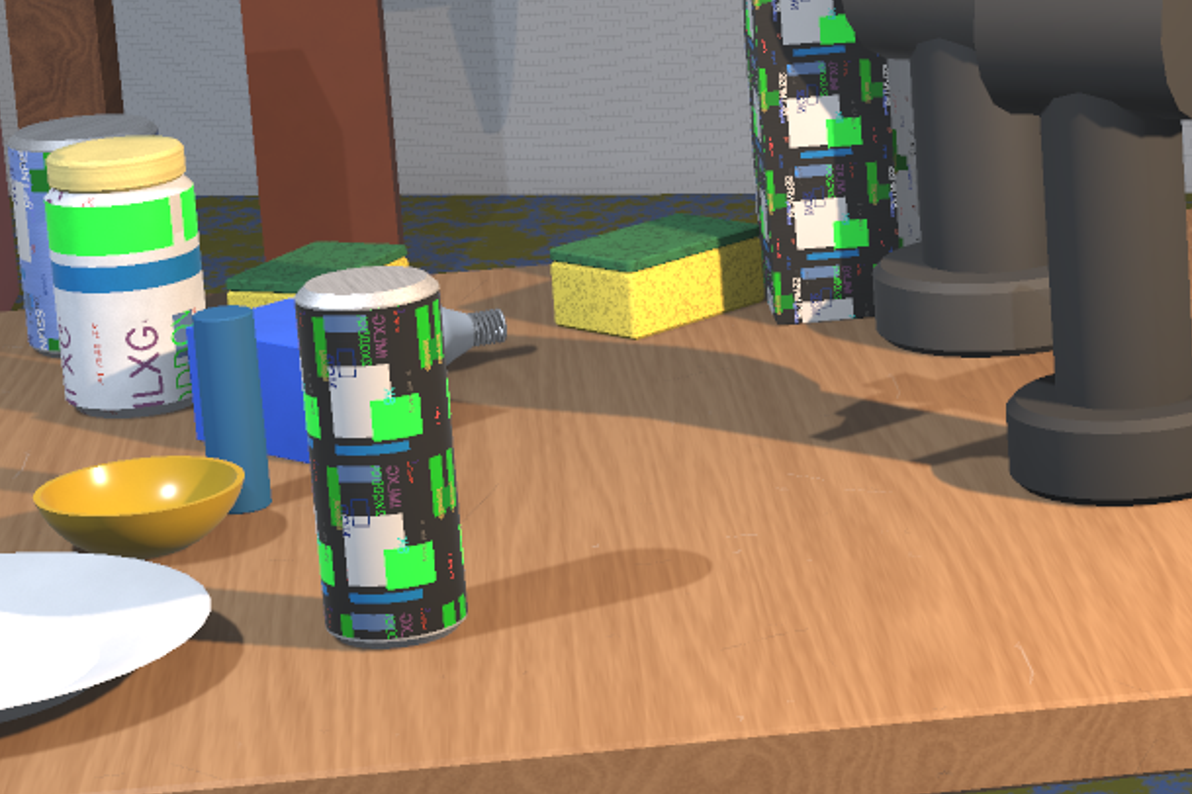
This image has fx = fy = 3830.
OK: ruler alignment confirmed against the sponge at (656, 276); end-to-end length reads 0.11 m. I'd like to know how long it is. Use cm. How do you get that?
Actual span = 11.0 cm (your figure)
So the length is 11.0 cm.
